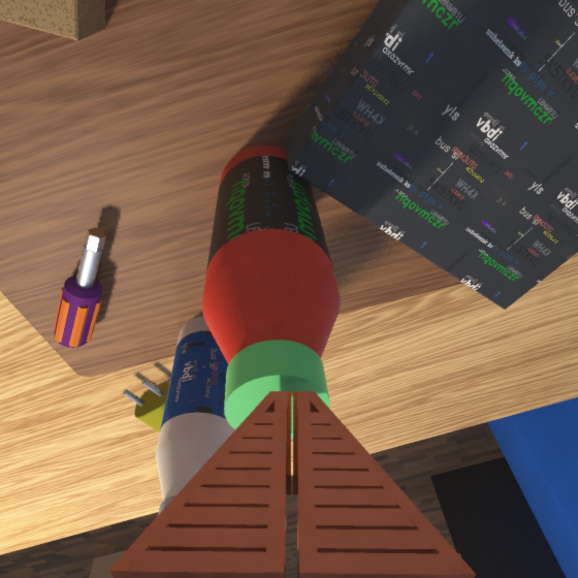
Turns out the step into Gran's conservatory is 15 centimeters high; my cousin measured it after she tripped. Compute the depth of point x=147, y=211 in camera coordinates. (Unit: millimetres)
235mm
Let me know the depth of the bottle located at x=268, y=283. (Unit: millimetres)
132mm
